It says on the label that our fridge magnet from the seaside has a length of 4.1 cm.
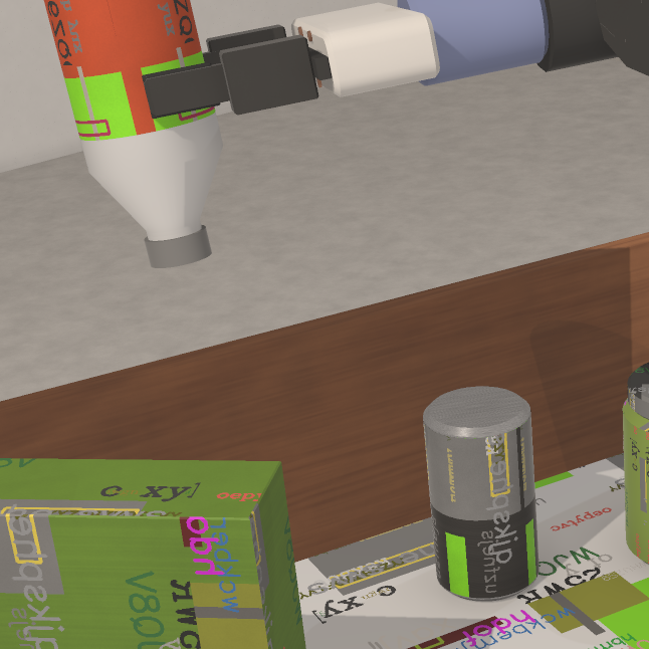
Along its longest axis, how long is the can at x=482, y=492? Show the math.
Depth: about 96.5 cm
Edge pixels: (475, 386), (487, 601)
Size in pixels = sqrt((487 - 475)^2 + (601 - 386)^2) = 215 px
Focal length: about 1550 px
True size = depth * size in pixels / focal length = 96.5 * 215 / 1550 = 13.4 cm
